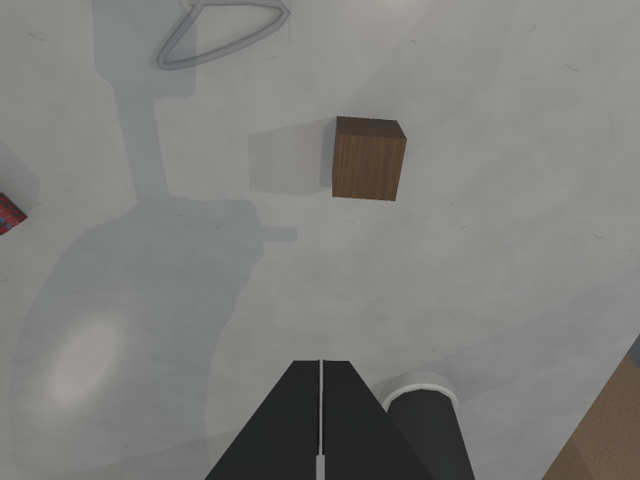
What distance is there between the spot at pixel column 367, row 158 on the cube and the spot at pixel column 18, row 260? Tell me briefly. roughly 36 centimeters
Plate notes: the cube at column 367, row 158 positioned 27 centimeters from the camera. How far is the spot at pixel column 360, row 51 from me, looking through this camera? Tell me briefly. The depth is 28 centimeters.
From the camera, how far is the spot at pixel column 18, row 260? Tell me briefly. That's 38 centimeters.
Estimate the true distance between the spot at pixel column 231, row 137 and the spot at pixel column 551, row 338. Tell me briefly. I get 39 centimeters.
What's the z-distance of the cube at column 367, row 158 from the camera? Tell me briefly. Based on your figure, 27 centimeters.
